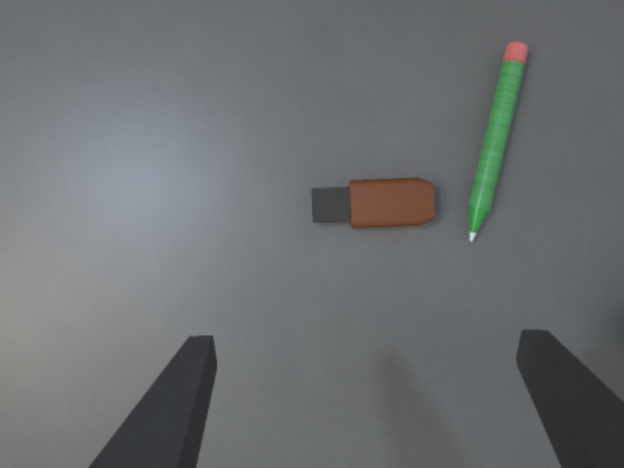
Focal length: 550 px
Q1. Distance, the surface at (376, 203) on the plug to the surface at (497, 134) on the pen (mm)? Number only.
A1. 61

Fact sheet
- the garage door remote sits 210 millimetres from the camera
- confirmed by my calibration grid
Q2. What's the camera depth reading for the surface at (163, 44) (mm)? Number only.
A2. 258

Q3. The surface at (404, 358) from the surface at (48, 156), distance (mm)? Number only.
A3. 188

